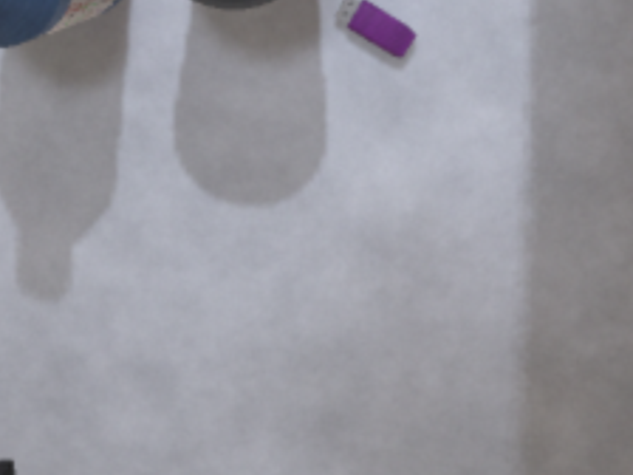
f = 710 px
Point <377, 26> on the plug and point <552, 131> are 125 mm apart.
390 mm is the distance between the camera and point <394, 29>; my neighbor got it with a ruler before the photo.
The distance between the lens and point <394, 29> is 390 mm.
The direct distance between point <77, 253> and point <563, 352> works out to 332 mm.
